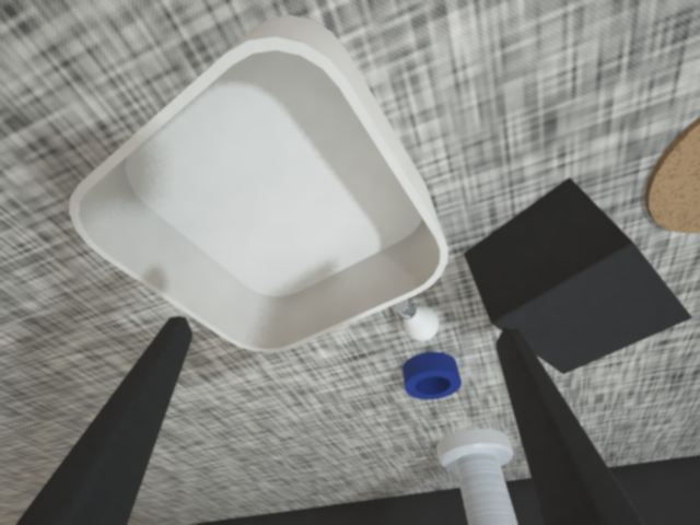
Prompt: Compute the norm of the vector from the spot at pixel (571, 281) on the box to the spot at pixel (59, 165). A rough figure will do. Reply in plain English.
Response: Looks like 28 centimeters.

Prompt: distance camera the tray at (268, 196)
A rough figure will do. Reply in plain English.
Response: The depth is 21 centimeters.

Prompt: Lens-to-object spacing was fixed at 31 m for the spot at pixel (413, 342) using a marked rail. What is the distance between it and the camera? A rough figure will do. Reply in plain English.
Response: That 31 m doesn't fit this picture. I'd estimate 31 centimeters.

